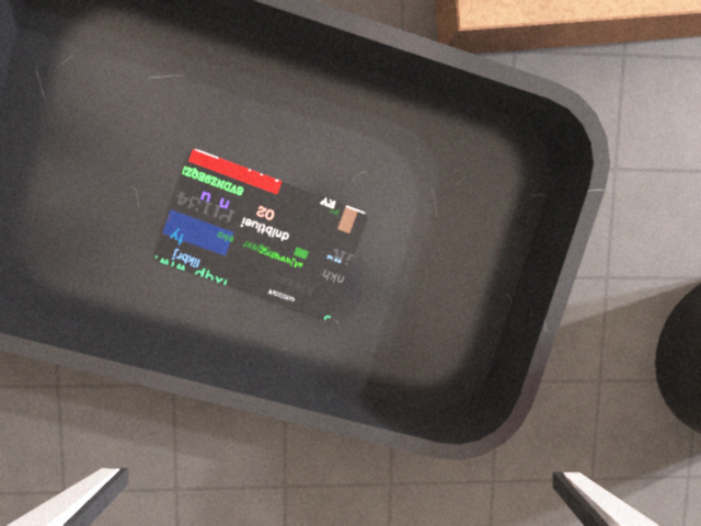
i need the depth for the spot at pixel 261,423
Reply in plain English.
Its depth is about 9 inches.
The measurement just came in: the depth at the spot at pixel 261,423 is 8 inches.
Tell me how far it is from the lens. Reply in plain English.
It's 8 inches.
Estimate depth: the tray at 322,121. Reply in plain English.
The depth is 7 inches.
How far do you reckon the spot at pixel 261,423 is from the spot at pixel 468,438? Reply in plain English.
Straight line: 3 inches.
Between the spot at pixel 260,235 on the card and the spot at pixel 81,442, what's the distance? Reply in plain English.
5 inches
